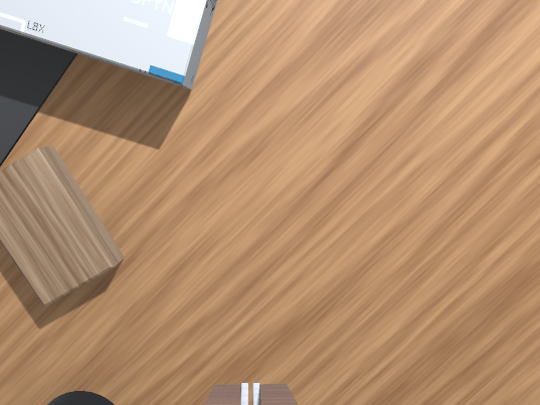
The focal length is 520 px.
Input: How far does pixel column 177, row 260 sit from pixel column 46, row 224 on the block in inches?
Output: 2.7
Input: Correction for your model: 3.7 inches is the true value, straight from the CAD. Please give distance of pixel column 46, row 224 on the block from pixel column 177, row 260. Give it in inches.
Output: 3.7
